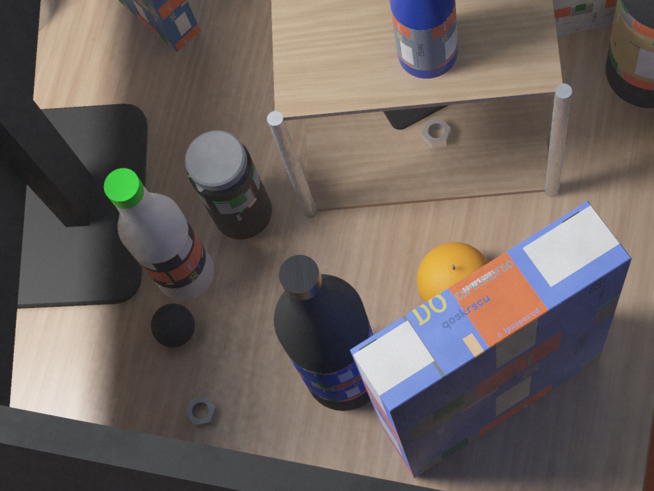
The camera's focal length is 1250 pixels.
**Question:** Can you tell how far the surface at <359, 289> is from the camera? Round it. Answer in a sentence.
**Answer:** It's about 48 inches away.

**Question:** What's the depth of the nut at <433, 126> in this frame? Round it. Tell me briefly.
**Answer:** Around 50 inches.

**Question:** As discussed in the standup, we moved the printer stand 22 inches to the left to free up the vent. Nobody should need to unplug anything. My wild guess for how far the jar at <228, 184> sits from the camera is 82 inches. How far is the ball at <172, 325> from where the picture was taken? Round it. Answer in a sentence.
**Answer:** The depth is 47 inches.

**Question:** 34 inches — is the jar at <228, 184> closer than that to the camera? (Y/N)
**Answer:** N

